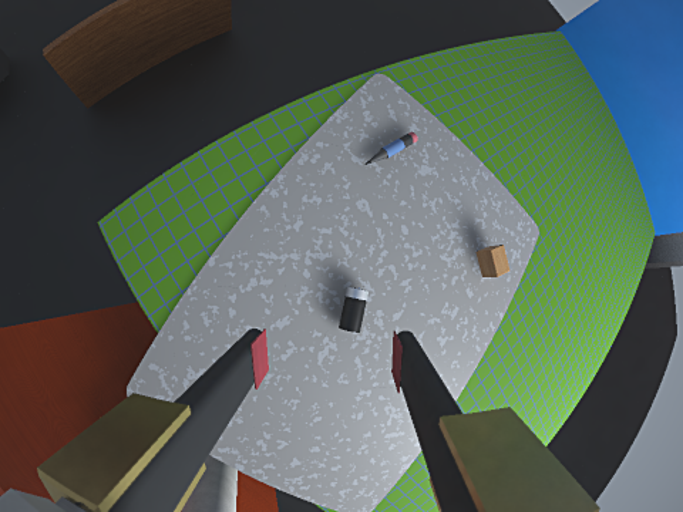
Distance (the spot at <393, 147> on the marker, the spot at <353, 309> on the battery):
21.5 cm.
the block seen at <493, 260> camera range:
38.9 cm.
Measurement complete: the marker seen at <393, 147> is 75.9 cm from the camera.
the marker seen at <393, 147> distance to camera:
75.9 cm.
